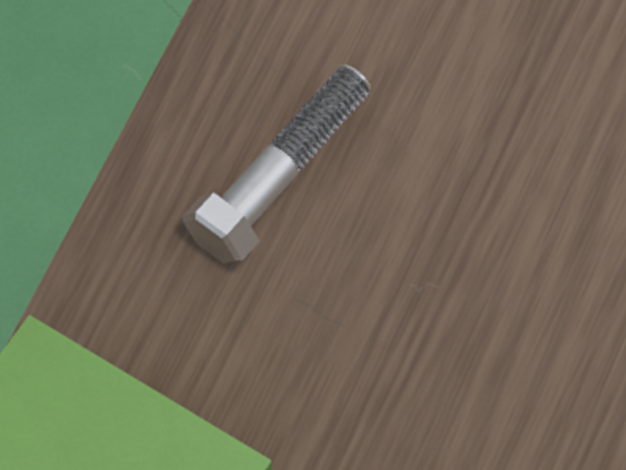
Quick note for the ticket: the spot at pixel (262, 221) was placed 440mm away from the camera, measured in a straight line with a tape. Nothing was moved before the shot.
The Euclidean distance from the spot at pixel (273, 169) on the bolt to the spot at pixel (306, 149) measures 6mm.
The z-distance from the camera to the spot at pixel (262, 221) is 440mm.
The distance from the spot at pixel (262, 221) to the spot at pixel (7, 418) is 57mm.
